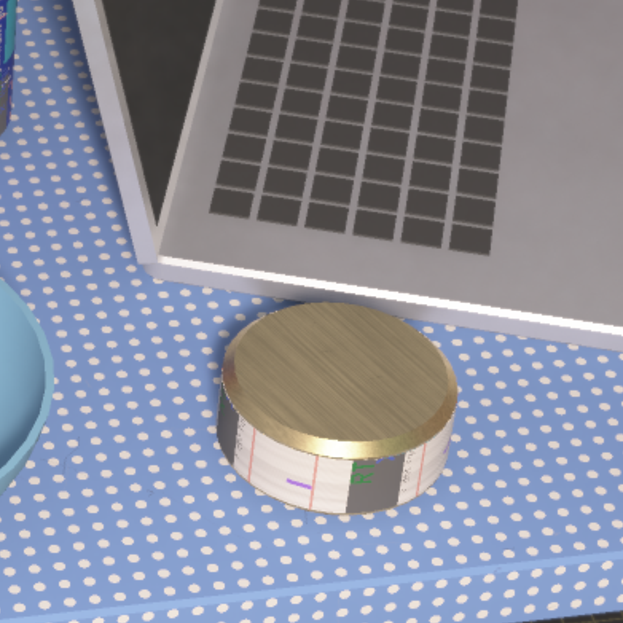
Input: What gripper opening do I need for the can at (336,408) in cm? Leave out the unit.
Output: 8.3
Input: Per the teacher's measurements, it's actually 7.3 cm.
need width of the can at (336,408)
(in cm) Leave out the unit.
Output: 7.3
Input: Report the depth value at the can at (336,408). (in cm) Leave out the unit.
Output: 94.6
